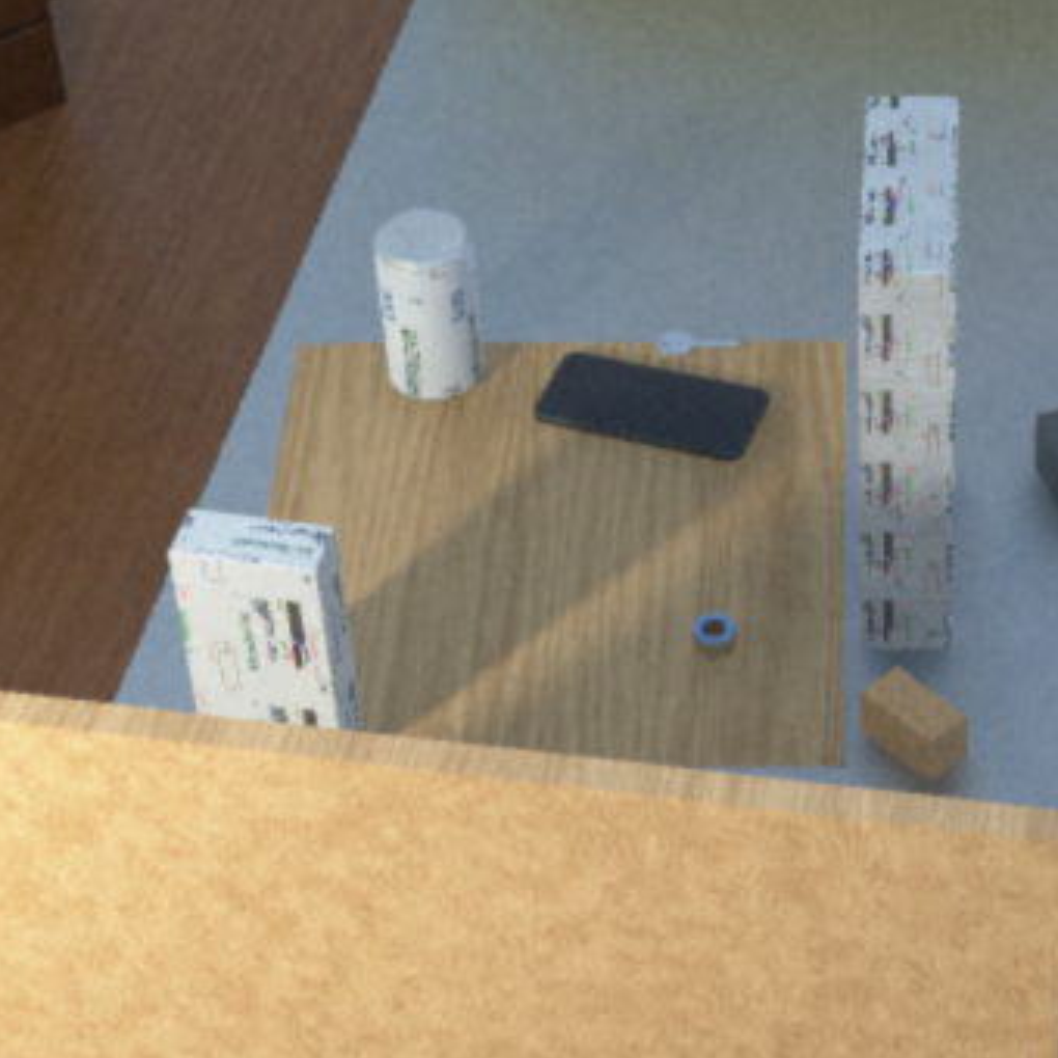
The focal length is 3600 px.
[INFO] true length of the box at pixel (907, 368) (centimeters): 35
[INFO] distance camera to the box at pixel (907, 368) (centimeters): 212
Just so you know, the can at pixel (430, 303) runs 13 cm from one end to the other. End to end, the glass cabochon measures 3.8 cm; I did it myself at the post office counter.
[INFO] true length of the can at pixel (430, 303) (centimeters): 13
